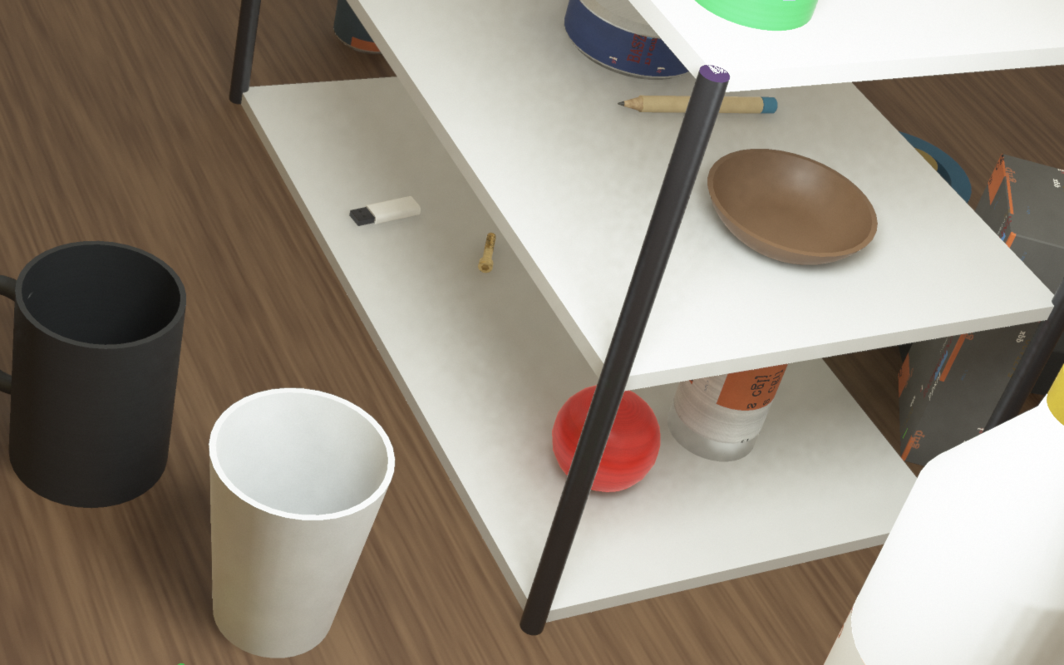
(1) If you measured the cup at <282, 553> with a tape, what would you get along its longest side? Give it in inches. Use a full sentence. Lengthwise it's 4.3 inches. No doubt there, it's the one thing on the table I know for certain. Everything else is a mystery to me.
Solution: The longest visible dimension of the cup at <282, 553> is 4.3 inches.
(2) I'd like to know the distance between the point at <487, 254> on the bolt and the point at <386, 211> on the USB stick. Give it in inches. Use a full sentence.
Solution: A string stretched from the point at <487, 254> on the bolt to the point at <386, 211> on the USB stick would measure 2.4 inches.
